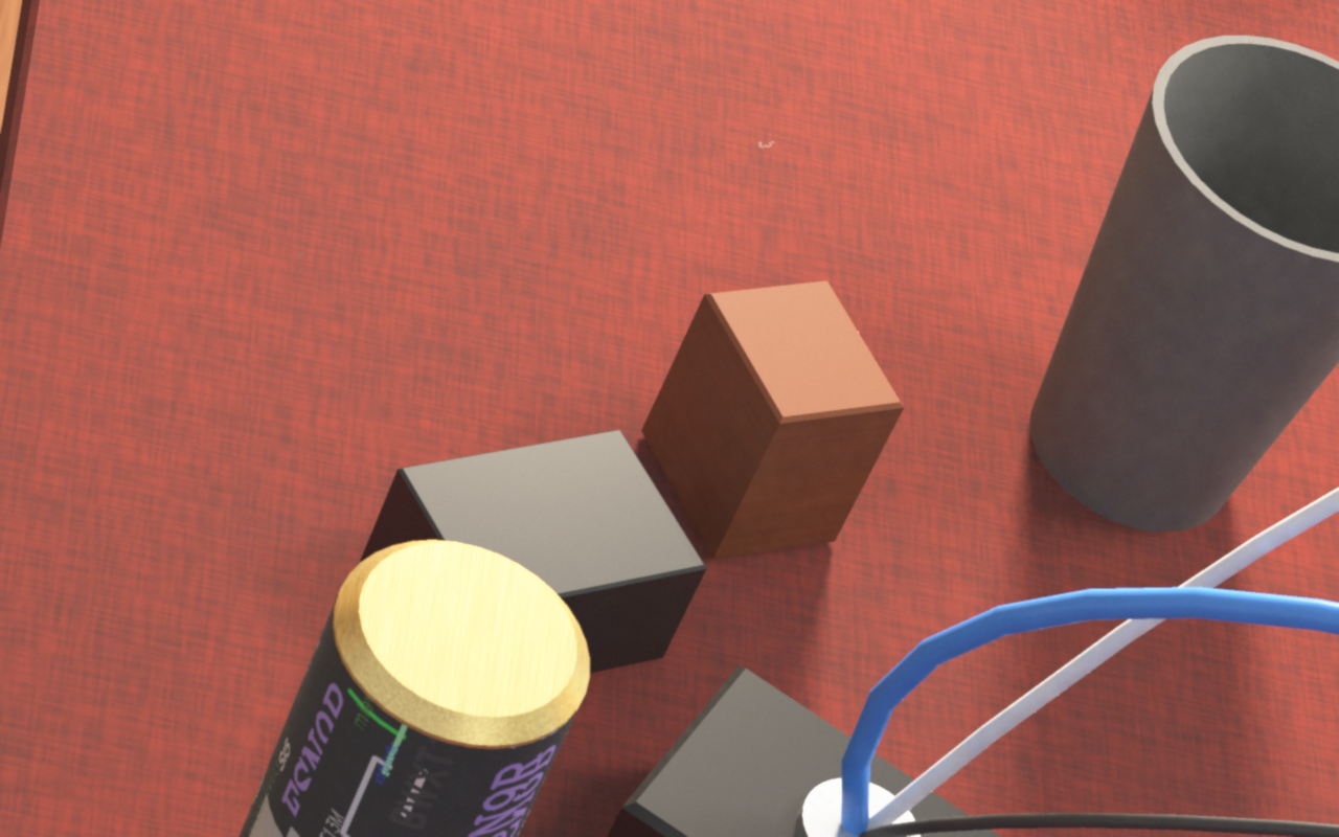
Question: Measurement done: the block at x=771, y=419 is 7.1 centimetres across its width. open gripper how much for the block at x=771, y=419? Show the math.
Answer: Real size: about 7.1 cm (as stated)
So the width is 7.1 cm.
